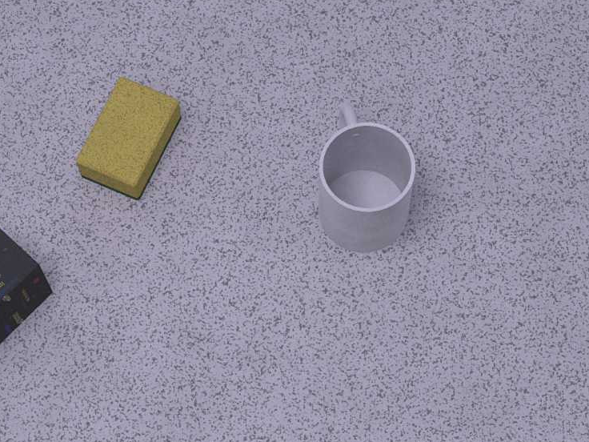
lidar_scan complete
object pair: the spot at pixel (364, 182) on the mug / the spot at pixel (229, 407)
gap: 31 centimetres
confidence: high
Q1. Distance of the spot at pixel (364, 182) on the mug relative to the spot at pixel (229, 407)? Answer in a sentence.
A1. Going straight from the spot at pixel (364, 182) on the mug to the spot at pixel (229, 407) covers 31 centimetres.

